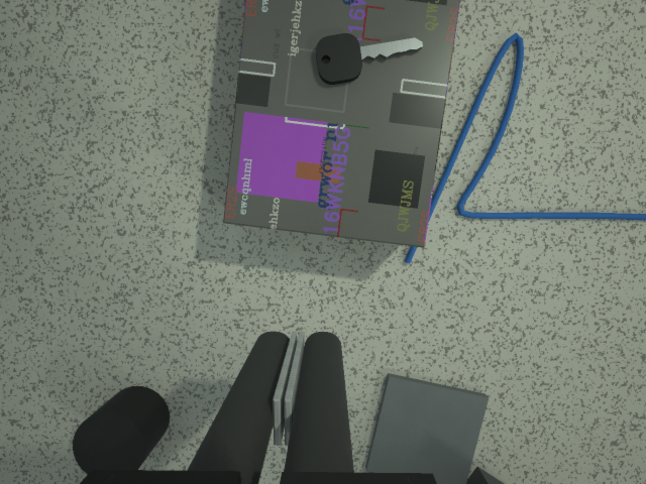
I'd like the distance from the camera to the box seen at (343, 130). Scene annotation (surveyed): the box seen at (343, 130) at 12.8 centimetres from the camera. 12.8 centimetres
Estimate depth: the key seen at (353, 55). about 12.3 centimetres
